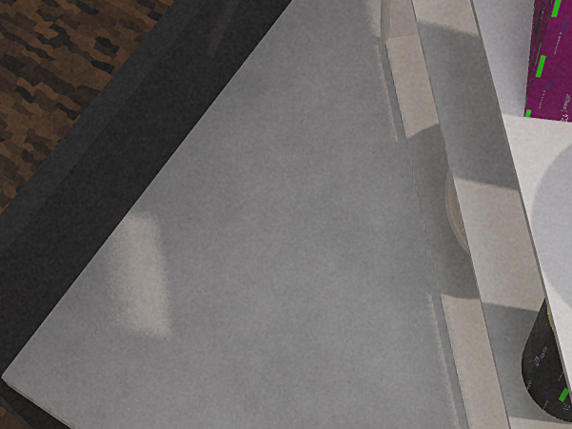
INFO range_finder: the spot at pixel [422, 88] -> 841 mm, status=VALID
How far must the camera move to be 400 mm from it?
441 mm.
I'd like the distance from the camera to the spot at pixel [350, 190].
821 mm.
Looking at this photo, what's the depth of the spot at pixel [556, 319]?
463 mm.
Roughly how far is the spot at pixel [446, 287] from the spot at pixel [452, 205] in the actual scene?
52 mm.
